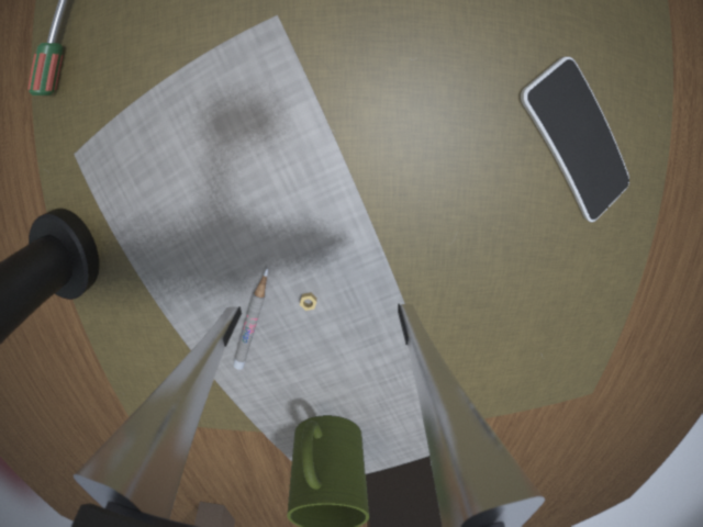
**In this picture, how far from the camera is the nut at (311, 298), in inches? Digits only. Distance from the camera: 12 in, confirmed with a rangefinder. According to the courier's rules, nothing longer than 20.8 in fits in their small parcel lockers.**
12

